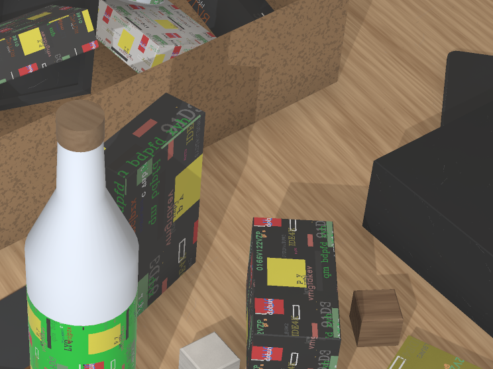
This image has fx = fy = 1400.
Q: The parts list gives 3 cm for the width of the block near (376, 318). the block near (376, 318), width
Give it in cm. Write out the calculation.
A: Actual size = 3.0 cm (from the question)
So the width is 3.0 cm.
